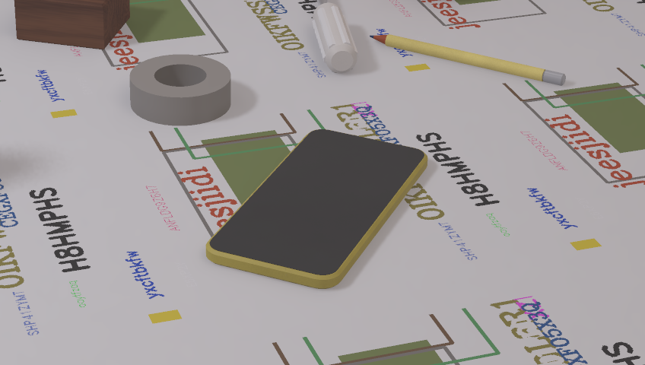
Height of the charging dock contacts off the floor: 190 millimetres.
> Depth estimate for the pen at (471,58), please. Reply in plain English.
The range from the camera to the pen at (471,58) is 1088 millimetres.
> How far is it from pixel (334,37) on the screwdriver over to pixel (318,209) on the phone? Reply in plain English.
A straight line from pixel (334,37) on the screwdriver to pixel (318,209) on the phone would be 202 millimetres long.
